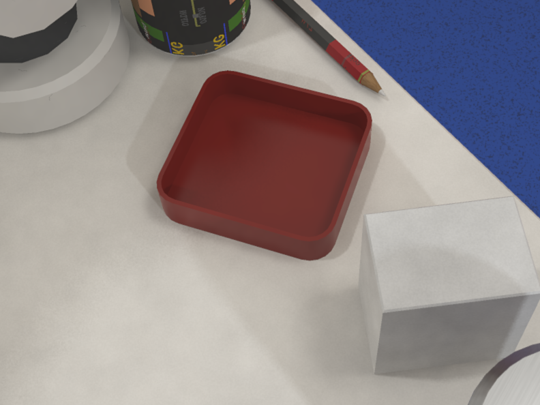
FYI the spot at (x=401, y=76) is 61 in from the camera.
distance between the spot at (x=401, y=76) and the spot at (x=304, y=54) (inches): 38.7
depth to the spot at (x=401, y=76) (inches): 61
